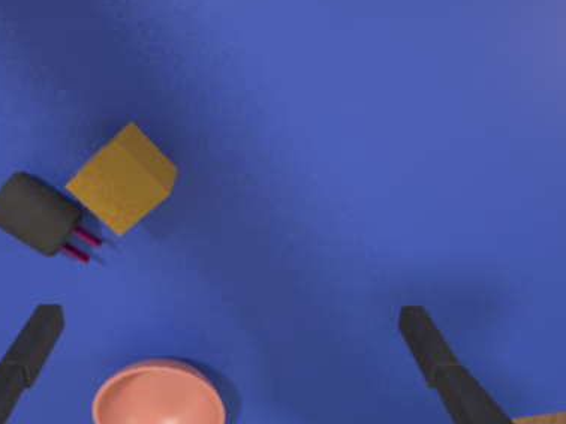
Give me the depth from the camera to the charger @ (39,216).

22 cm.

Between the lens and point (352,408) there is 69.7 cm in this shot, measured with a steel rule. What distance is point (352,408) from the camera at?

69.7 cm.

